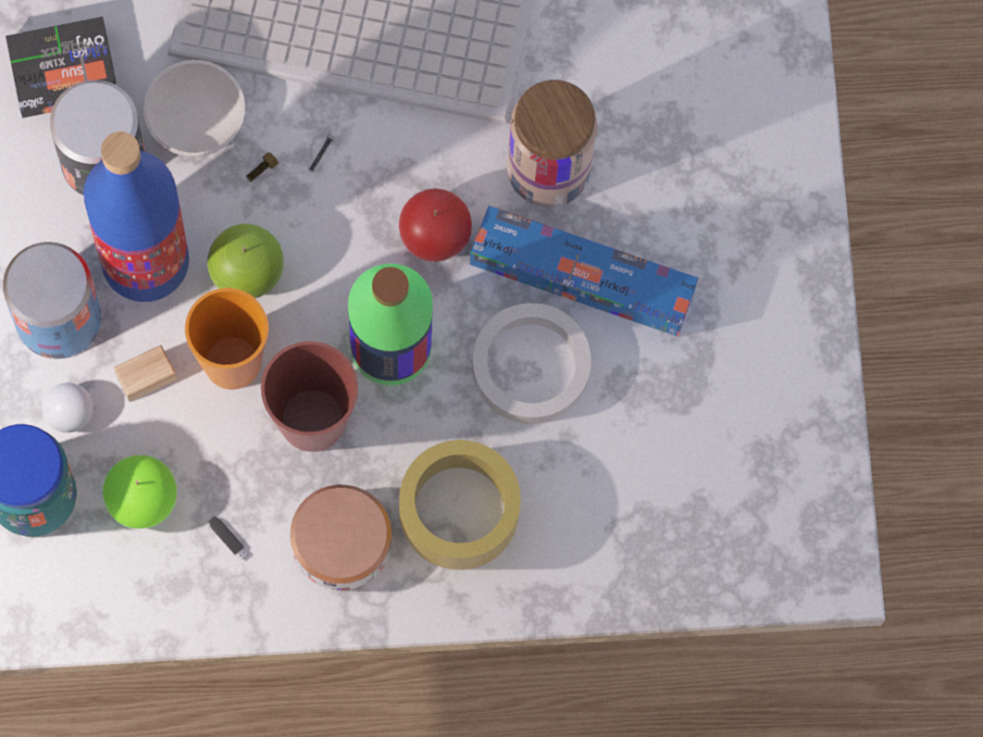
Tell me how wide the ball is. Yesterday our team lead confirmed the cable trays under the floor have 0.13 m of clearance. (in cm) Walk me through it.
Distance ≈ 318.4 cm
Edges: (43, 415), (91, 399)
Size in the image = sqrt((91 - 43)^2 + (415 - 399)^2) = 51 px
Focal length ≈ 3780 px
True size = distance * size in the image / focal length = 318.4 * 51 / 3780 = 4.3 cm
